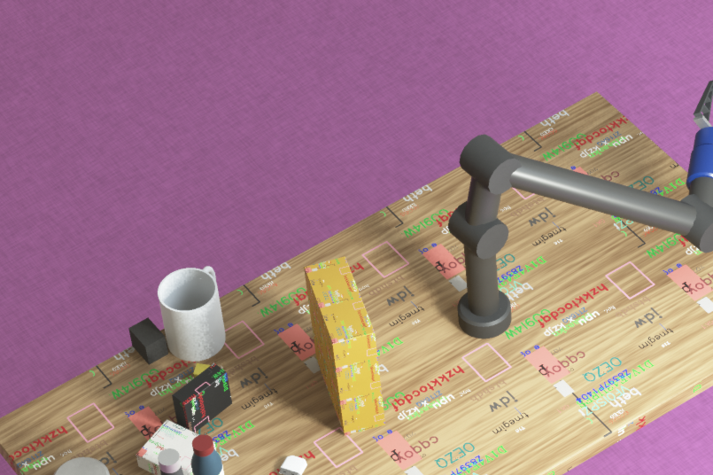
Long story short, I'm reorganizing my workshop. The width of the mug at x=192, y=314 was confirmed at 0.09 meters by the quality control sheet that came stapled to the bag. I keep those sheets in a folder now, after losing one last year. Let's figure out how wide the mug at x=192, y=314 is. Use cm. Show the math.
Actual size: about 9.0 cm (as stated)
There's nothing to calculate: the width is 9.0 cm.
